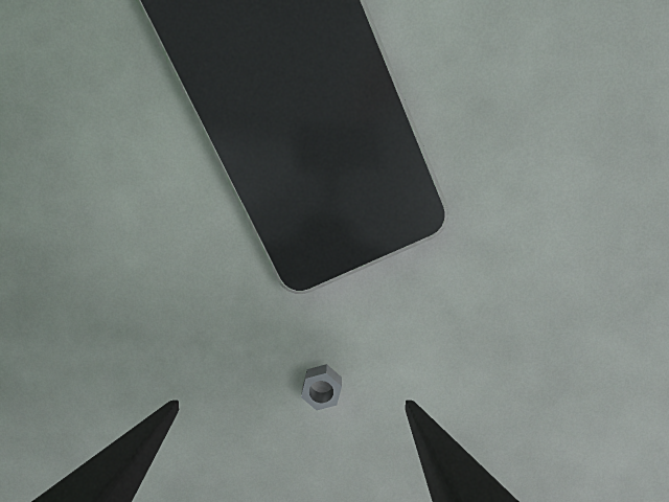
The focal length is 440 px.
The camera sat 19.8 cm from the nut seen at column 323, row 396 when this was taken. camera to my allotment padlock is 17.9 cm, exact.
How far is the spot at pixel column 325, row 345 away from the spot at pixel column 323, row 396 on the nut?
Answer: About 2.3 cm.
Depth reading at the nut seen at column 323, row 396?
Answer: 19.8 cm.
